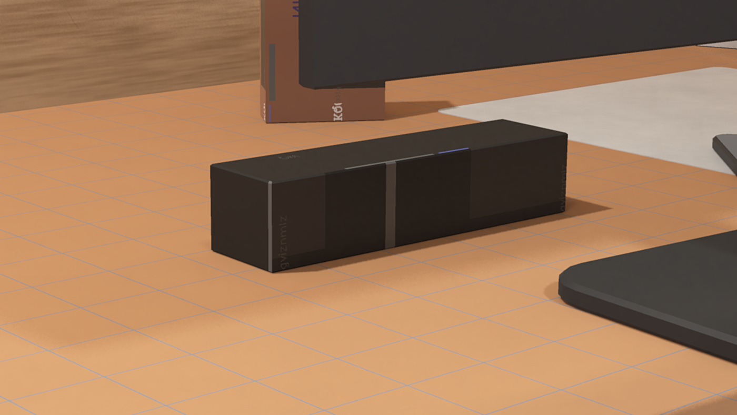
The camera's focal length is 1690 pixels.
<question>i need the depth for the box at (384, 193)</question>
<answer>30 inches.</answer>
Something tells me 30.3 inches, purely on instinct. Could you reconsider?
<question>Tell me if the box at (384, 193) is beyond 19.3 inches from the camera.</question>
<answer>Yes.</answer>
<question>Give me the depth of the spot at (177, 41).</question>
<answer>53.4 inches.</answer>
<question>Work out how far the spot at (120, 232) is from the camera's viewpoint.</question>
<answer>31.3 inches.</answer>
